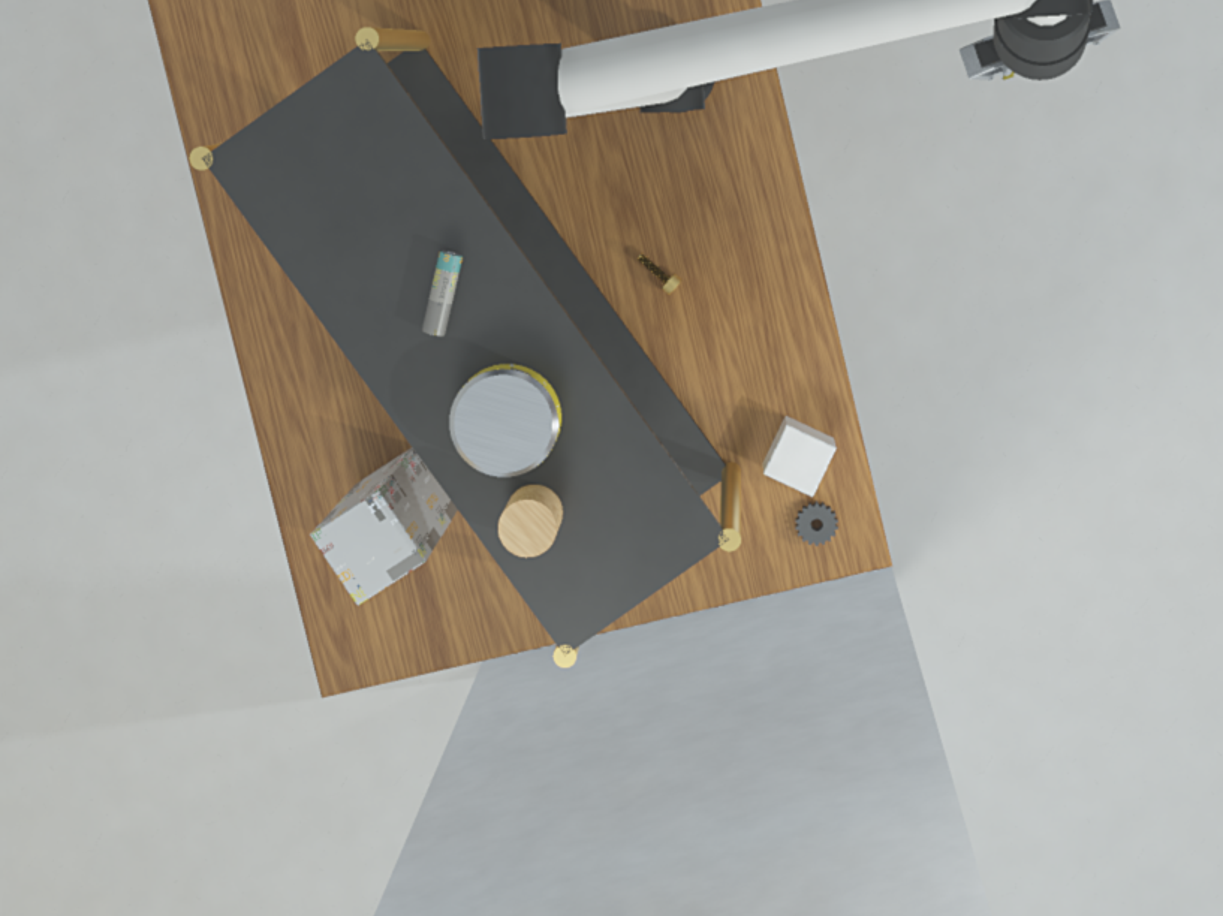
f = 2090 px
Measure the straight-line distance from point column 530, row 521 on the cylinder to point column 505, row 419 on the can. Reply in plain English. Looks like 0.3 ft.
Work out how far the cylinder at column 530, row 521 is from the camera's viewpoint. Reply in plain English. 5.3 ft from the camera.
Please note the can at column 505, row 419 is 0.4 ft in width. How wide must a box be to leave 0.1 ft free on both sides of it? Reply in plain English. It works out to 0.6 ft.
